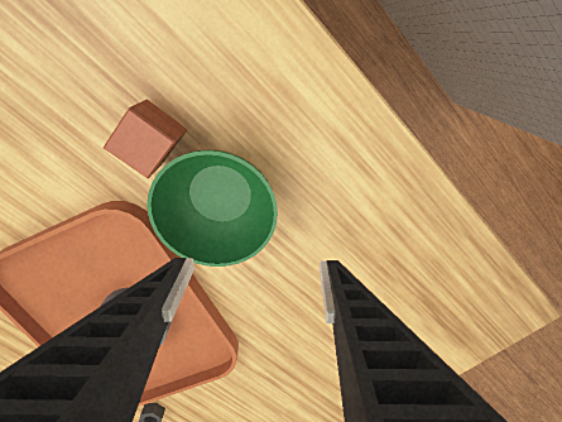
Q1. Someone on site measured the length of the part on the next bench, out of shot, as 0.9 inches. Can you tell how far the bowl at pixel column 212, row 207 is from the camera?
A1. 12.6 inches

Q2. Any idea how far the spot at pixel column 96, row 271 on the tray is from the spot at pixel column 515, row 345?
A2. 56.2 inches

